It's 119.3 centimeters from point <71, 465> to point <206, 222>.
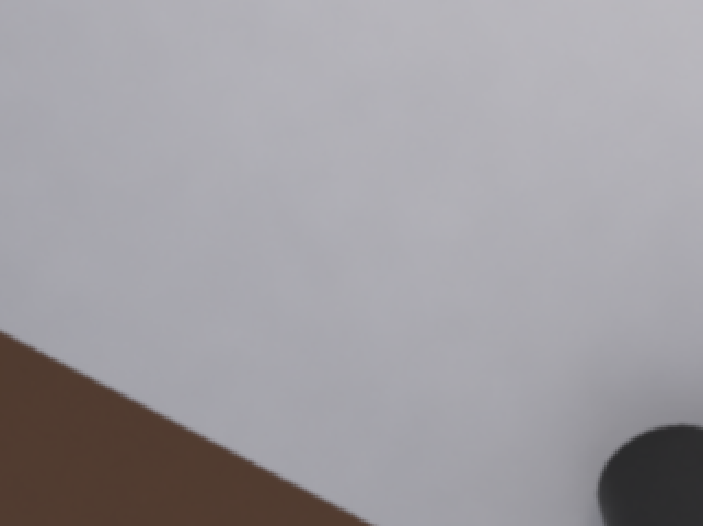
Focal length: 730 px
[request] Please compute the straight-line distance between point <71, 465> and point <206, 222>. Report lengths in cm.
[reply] 119.3 centimeters
